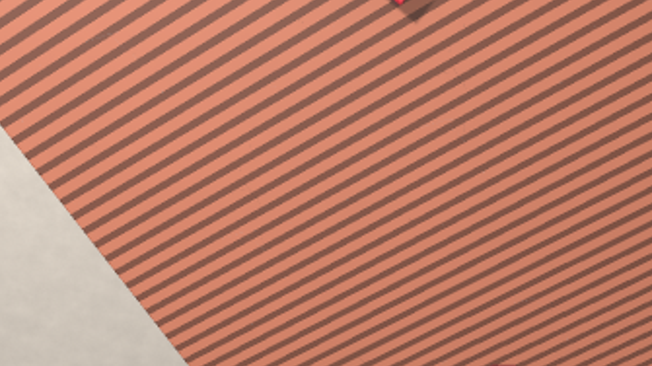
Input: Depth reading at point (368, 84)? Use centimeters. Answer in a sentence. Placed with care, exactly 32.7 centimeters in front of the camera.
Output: The camera sees point (368, 84) at a depth of 32.7 centimeters.
